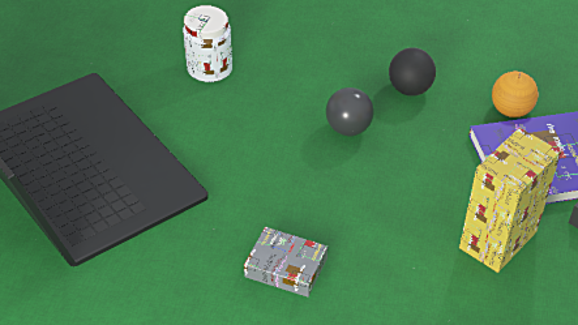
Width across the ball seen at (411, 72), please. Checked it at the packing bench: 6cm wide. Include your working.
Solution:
Real size ≈ 6.0 cm (given)
Answer: 6.0 cm
